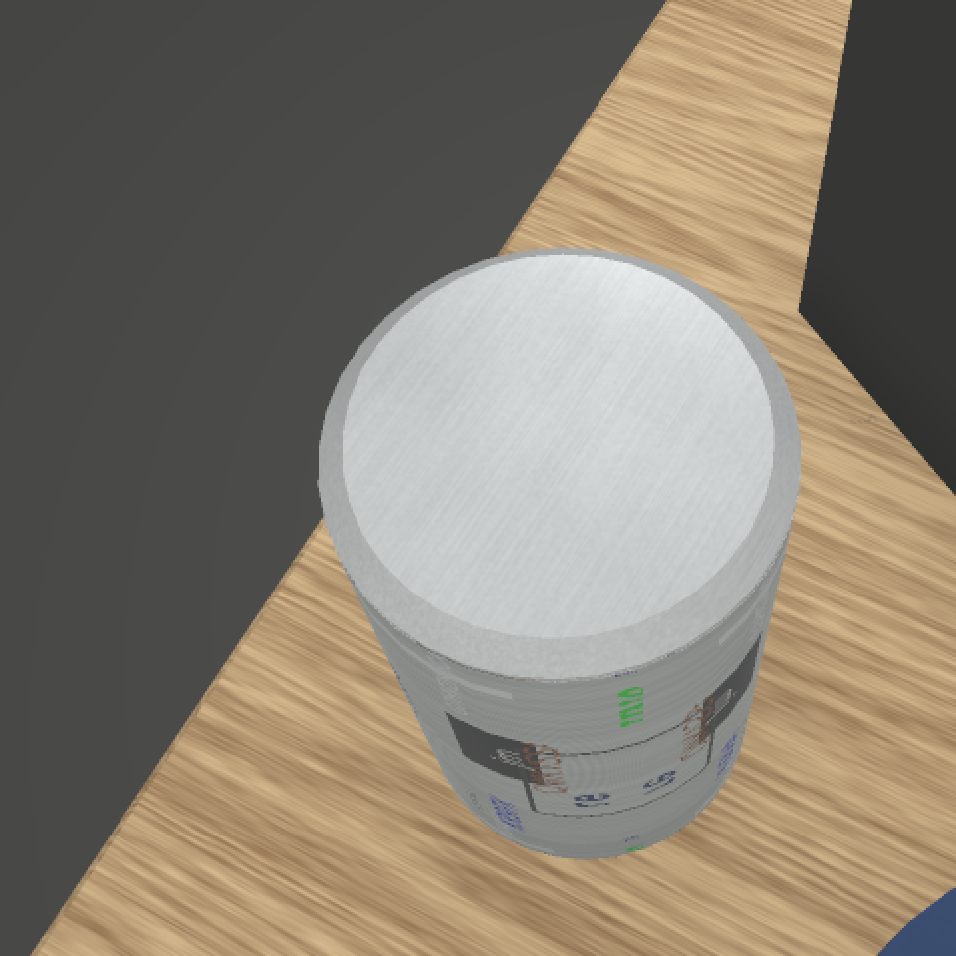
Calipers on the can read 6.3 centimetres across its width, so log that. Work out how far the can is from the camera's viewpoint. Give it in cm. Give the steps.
True size = 6.3 cm, as given
Edge pixels: (321, 495), (774, 597)
Size in the image = √((774 − 321)² + (597 − 495)²) = 464 px
Focal length ≈ 1450 px
Distance from the camera = focal length × true size ÷ size in the image = 1450 × 6.3 ÷ 464 = 19.7 cm
